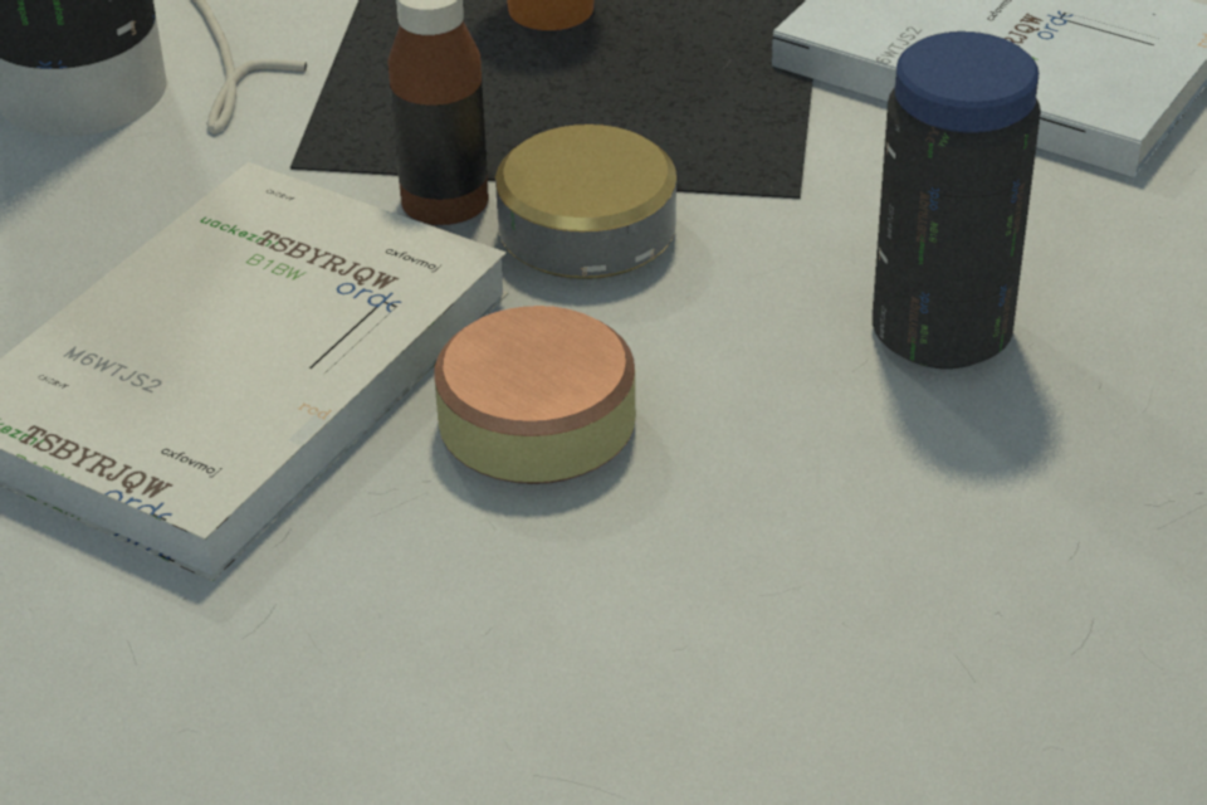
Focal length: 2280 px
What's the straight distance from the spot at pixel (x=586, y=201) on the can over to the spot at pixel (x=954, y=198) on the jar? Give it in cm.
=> 18.6 centimetres
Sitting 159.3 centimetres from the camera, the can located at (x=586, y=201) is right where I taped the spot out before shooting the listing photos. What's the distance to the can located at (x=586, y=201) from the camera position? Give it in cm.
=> 159.3 centimetres
